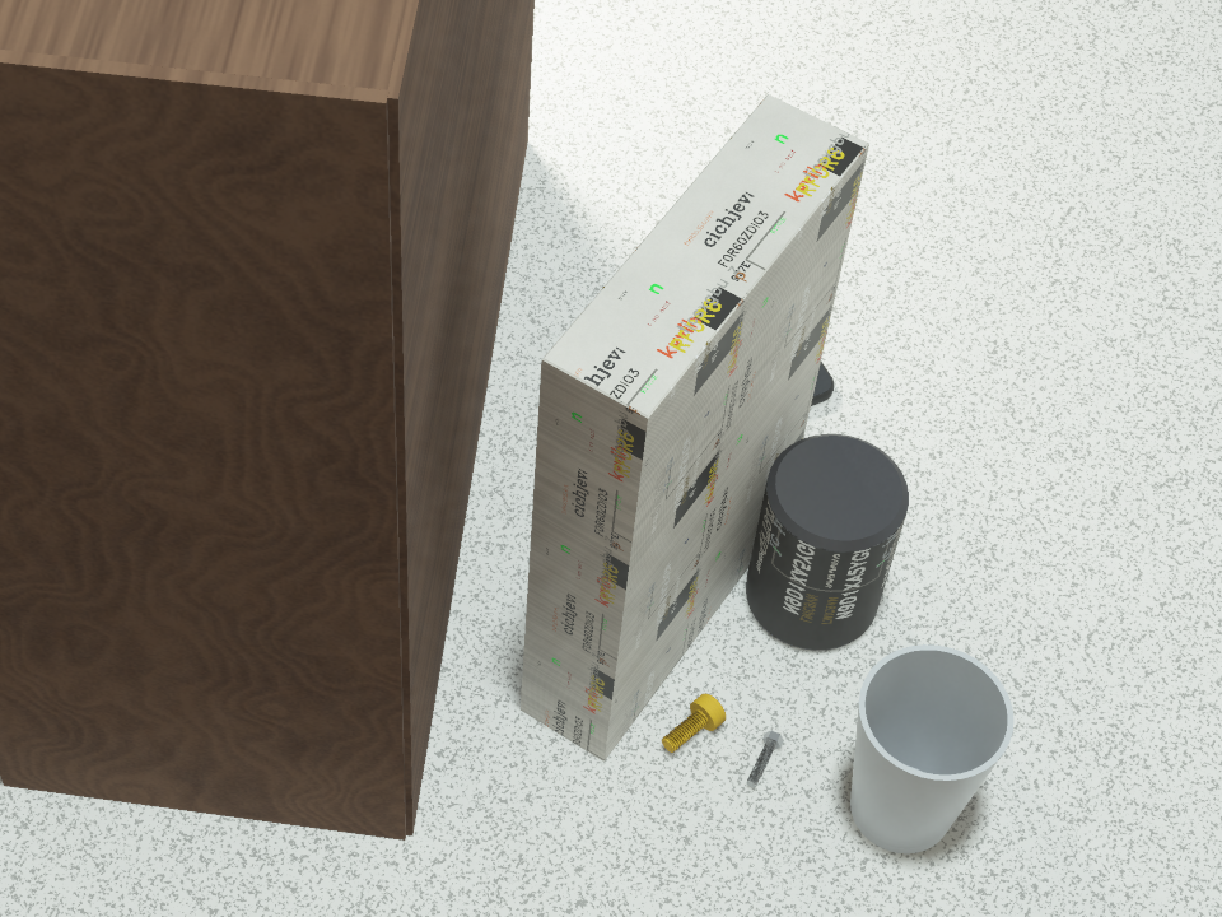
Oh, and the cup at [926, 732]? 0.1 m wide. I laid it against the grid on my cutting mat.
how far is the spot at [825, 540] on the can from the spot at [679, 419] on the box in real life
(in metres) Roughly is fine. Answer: 0.27 m
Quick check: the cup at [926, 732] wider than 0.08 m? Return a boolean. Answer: True
